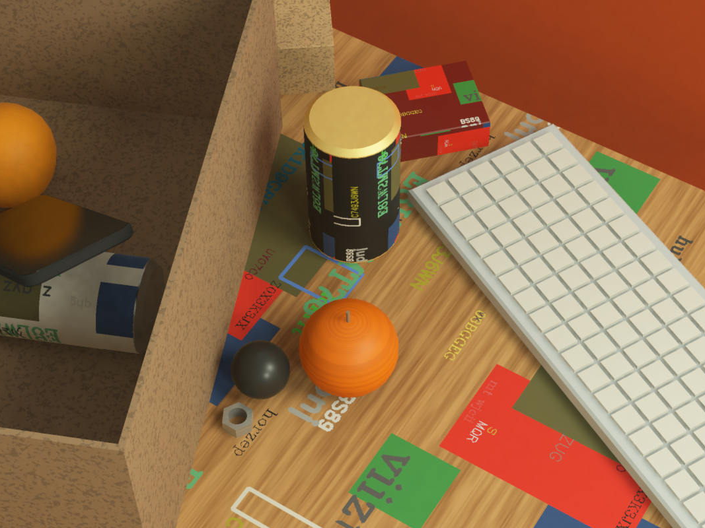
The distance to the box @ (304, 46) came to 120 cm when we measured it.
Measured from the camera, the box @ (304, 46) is 120 cm away.
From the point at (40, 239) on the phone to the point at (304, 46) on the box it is 29.7 cm.
